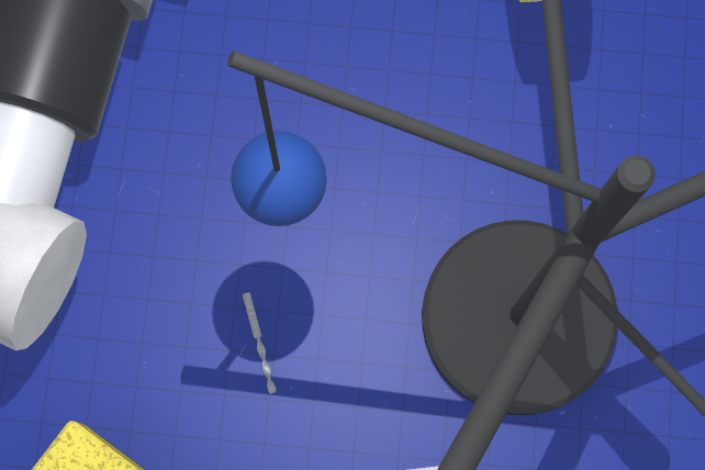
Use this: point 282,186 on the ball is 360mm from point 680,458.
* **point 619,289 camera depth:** 847mm
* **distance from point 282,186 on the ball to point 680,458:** 360mm
